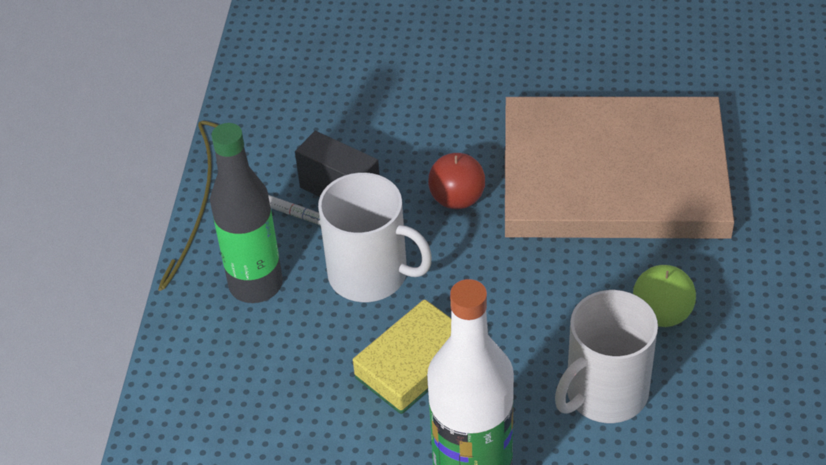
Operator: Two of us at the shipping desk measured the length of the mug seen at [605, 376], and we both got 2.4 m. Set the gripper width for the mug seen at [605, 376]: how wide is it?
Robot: 0.08 m
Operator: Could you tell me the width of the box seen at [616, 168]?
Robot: I'd say 0.25 m.
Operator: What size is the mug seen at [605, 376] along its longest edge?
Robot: That 2.4 m doesn't fit this picture. I'd estimate 0.13 m.
